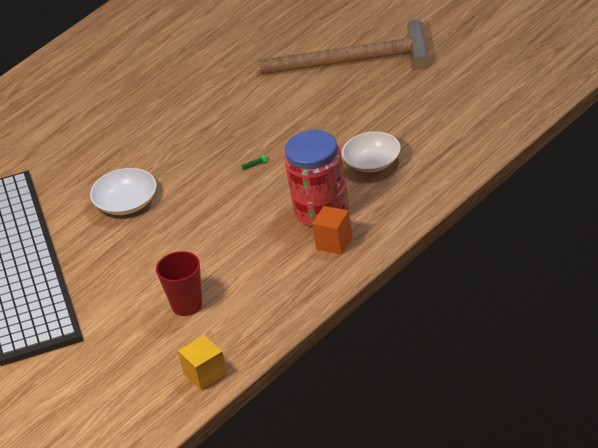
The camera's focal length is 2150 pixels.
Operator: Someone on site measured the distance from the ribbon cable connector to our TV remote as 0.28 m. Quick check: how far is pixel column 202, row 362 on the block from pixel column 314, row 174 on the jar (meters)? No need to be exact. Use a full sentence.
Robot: In the real scene, pixel column 202, row 362 on the block and pixel column 314, row 174 on the jar are separated by 0.4 m, point to point.
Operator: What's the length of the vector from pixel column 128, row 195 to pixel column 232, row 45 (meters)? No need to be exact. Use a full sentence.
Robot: Pixel column 128, row 195 and pixel column 232, row 45 are 0.4 m apart.
